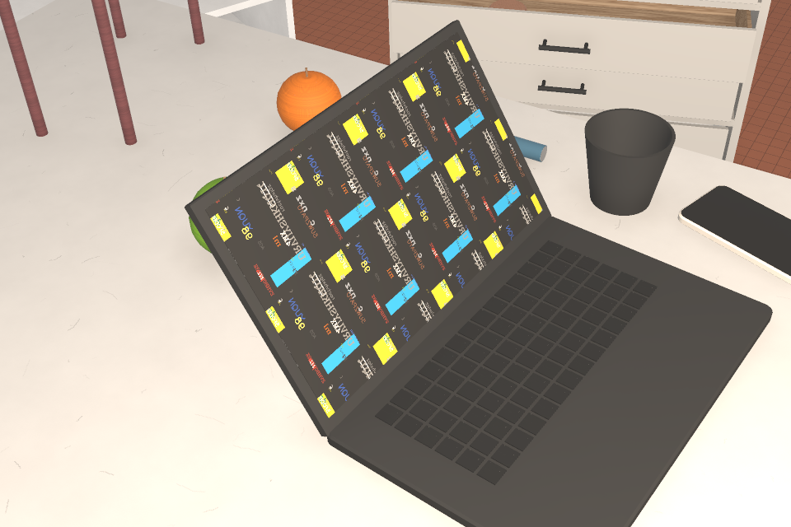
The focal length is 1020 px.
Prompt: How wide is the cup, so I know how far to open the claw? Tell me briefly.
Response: Roughly 7.2 cm.

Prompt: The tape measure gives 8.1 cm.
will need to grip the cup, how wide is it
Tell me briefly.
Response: 8.1 cm

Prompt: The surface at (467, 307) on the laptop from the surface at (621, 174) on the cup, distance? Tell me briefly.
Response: I get 23 cm.

